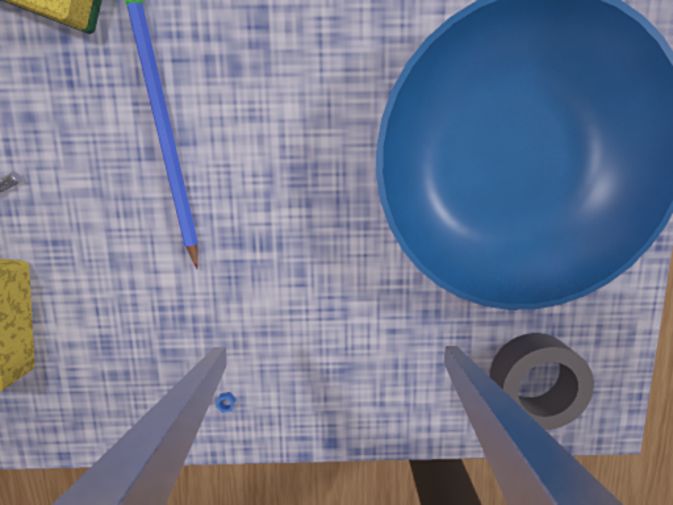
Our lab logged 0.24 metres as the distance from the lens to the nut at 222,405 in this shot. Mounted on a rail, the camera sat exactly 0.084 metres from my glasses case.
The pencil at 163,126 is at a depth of 0.203 metres.
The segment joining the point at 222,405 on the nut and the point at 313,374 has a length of 0.055 metres.
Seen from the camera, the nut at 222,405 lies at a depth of 0.24 metres.
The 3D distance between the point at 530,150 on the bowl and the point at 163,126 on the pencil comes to 0.18 metres.
